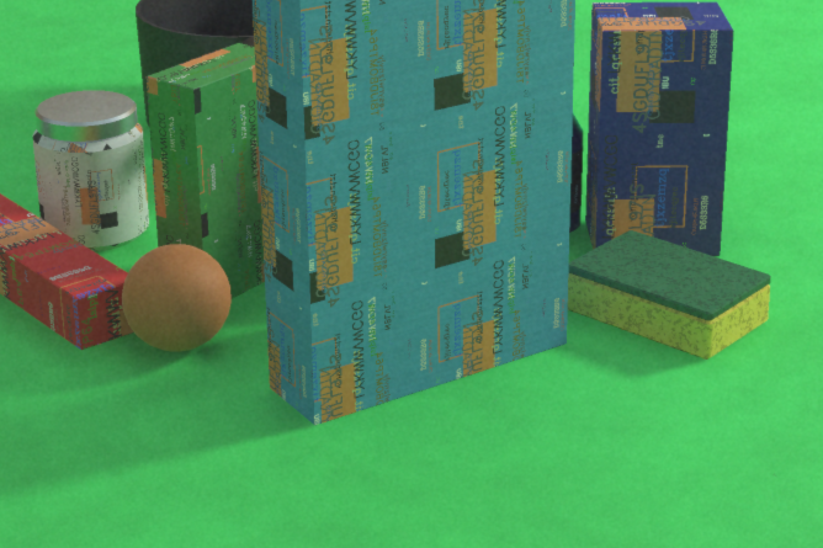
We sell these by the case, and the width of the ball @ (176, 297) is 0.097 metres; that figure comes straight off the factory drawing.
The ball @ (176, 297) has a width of 0.097 metres.
